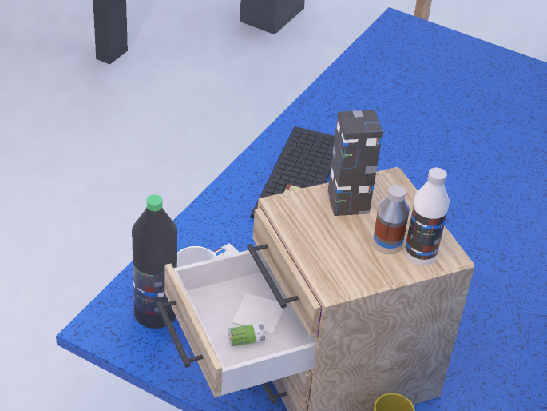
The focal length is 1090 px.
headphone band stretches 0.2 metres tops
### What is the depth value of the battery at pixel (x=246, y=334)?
1.95 metres.

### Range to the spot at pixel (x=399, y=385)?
2.07 metres.

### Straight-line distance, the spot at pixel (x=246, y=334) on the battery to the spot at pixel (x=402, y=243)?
0.32 metres.

